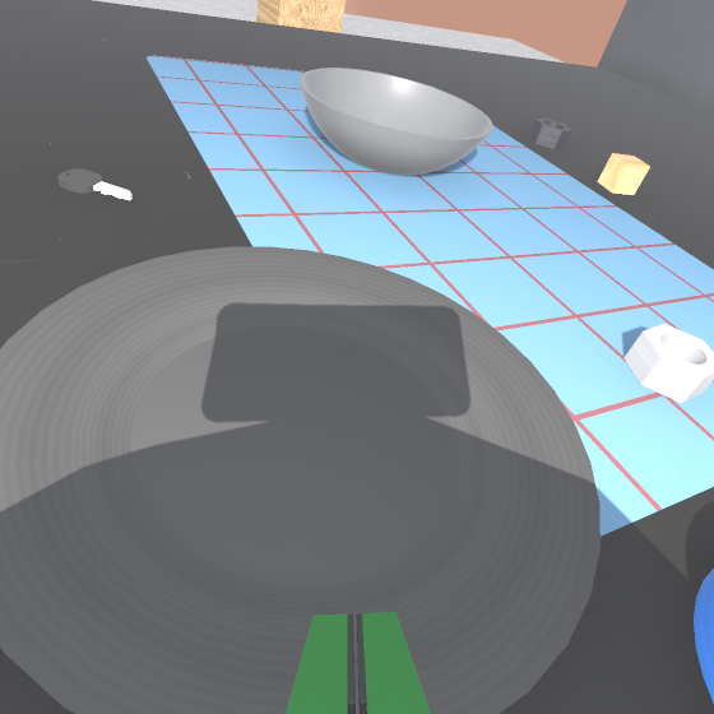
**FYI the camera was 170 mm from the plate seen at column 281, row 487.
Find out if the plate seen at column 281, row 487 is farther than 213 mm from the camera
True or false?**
False

